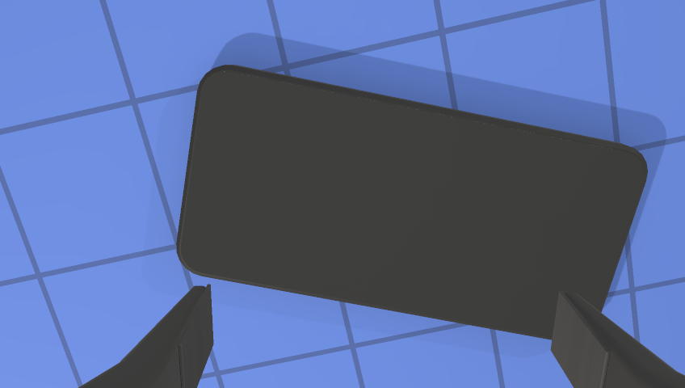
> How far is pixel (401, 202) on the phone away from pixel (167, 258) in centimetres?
8.7 cm
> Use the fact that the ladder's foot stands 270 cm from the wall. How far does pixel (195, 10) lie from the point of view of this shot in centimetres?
19.1 cm
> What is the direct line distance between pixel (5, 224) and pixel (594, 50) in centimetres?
21.3 cm
